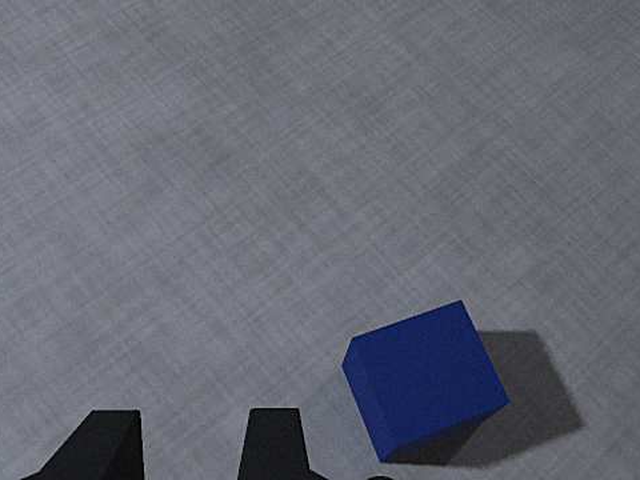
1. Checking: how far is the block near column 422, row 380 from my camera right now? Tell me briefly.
Its depth is about 20.2 cm.
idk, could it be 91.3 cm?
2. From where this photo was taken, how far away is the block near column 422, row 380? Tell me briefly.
The depth is 20.2 cm.
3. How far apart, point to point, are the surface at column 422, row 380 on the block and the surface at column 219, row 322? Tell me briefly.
It comes to 6.8 cm.
